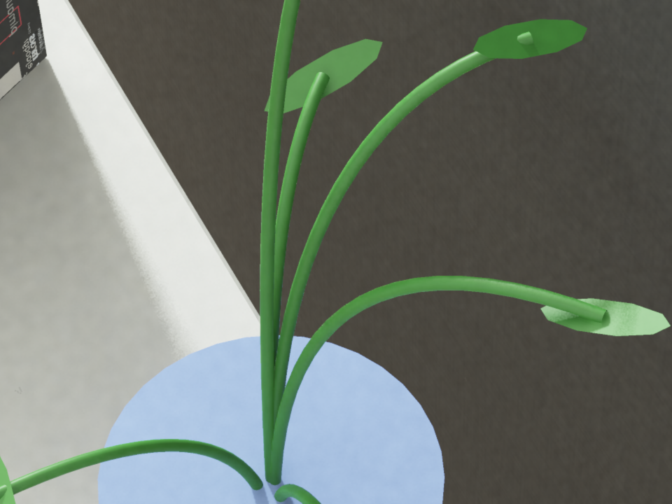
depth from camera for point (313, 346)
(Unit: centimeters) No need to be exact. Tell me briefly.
Roughly 80 cm from the viewpoint.
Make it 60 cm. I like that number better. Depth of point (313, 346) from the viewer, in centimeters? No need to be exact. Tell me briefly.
Approximately 80 cm.
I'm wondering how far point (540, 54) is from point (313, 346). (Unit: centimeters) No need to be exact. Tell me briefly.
Around 12 cm.
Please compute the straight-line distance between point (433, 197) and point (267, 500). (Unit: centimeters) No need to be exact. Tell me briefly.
45 cm
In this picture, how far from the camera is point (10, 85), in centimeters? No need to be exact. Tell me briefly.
Maybe 110 cm.
